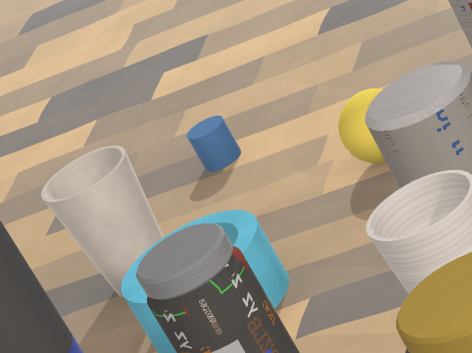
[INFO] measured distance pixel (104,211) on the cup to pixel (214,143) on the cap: 0.18 m
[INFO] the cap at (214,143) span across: 0.03 m
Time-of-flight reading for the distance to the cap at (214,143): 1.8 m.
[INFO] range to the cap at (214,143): 1.8 m
